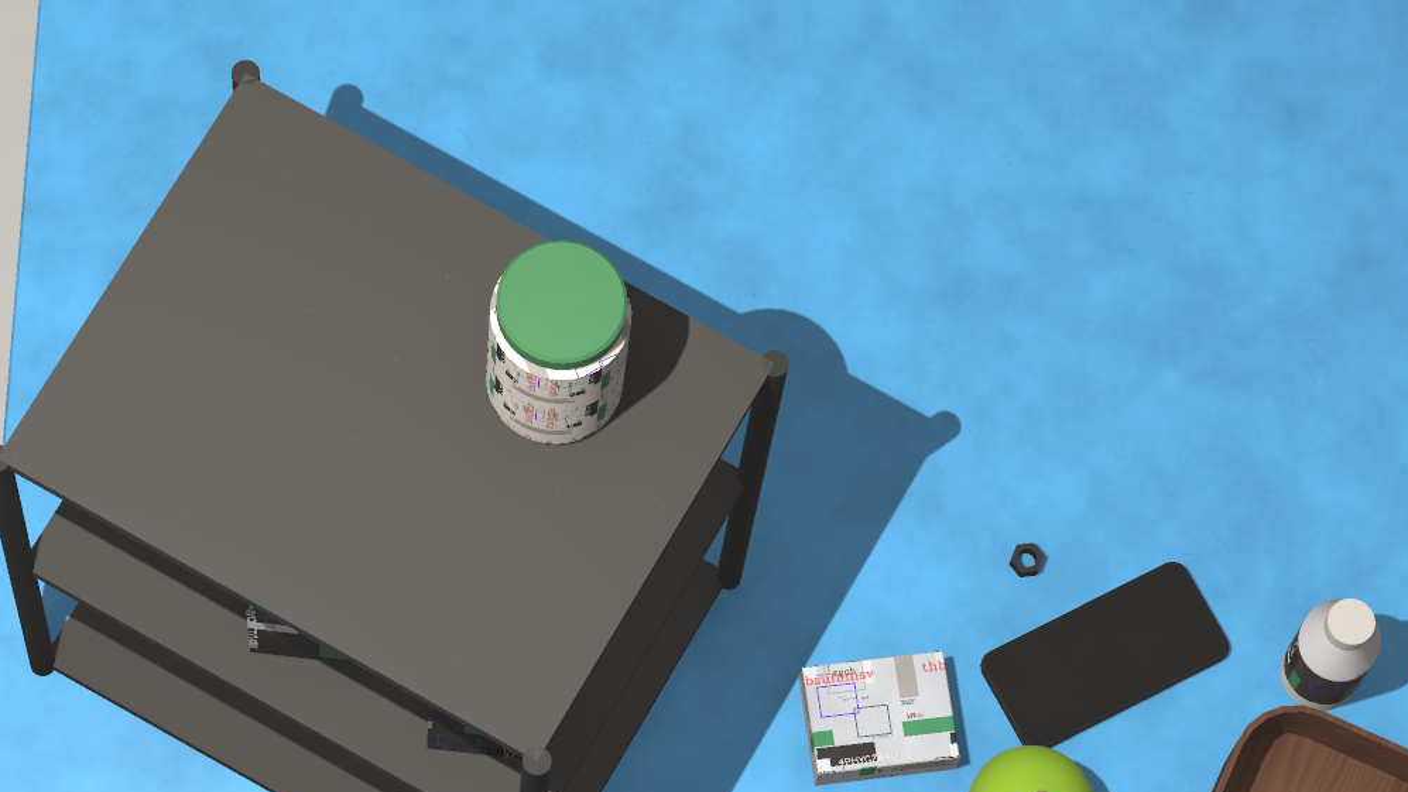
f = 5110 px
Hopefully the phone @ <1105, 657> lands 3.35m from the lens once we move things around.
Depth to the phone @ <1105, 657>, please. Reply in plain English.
The z-distance from the camera to the phone @ <1105, 657> is 3.28m.
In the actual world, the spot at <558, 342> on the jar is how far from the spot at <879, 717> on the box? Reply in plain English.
The distance from the spot at <558, 342> on the jar to the spot at <879, 717> on the box is 0.56m.
